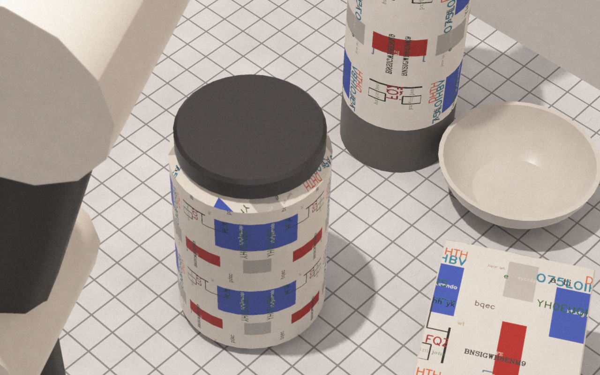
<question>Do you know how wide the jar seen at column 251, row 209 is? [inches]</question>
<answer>Maybe 3.4 in.</answer>
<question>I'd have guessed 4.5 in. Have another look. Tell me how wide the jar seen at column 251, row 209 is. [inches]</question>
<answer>3.4 in wide.</answer>
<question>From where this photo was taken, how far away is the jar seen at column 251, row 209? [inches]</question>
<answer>28.7 in, roughly.</answer>
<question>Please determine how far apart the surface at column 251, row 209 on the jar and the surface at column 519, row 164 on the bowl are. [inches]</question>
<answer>Straight line: 10.3 in.</answer>
